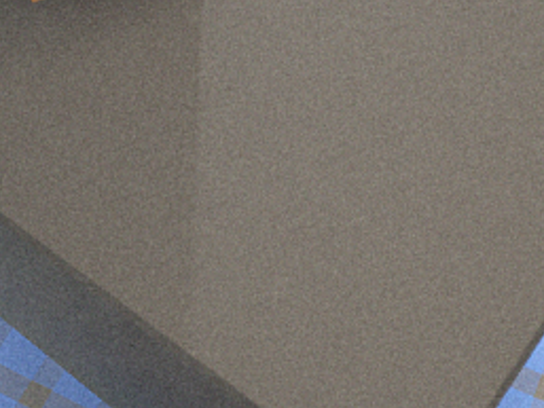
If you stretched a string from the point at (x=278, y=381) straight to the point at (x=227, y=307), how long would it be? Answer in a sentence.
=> The distance from the point at (x=278, y=381) to the point at (x=227, y=307) is 9 mm.
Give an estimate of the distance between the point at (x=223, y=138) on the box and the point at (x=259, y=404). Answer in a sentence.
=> A string stretched from the point at (x=223, y=138) on the box to the point at (x=259, y=404) would measure 31 mm.
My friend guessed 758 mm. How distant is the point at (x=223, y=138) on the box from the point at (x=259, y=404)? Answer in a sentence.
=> Between the point at (x=223, y=138) on the box and the point at (x=259, y=404), the distance is 31 mm.
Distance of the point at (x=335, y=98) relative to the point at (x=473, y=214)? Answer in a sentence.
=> Between the point at (x=473, y=214) and the point at (x=335, y=98), the distance is 21 mm.
